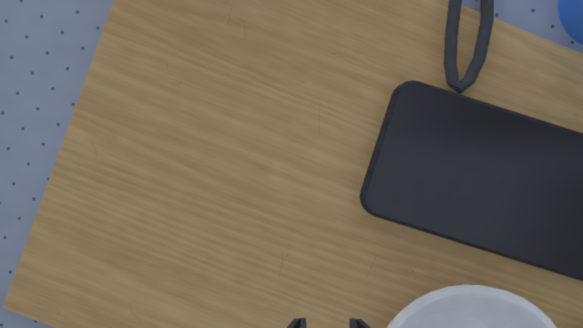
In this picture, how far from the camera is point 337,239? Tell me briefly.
Measured from the camera, point 337,239 is 0.236 meters away.
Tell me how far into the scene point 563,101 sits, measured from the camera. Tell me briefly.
The z-distance from the camera to point 563,101 is 0.232 meters.
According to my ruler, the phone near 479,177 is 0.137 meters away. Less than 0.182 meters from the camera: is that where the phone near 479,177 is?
yes
